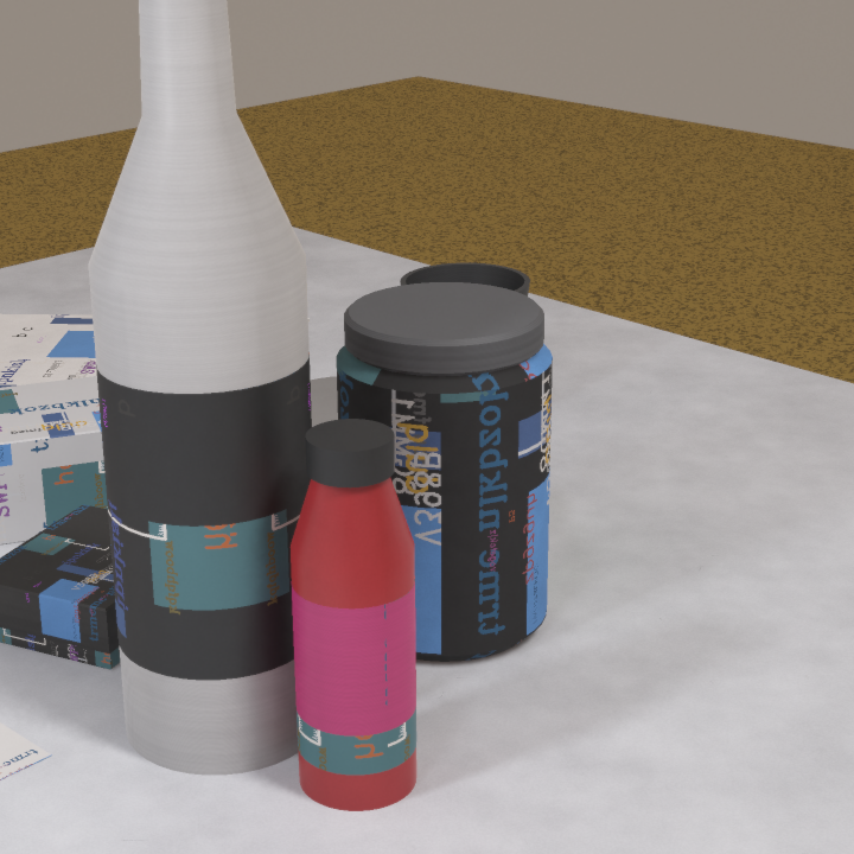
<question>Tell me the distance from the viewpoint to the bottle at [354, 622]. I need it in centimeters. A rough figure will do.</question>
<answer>58</answer>
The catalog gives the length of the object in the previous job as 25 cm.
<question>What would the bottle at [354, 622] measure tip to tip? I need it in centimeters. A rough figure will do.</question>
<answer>14</answer>
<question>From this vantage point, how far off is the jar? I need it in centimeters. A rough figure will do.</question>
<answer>67</answer>
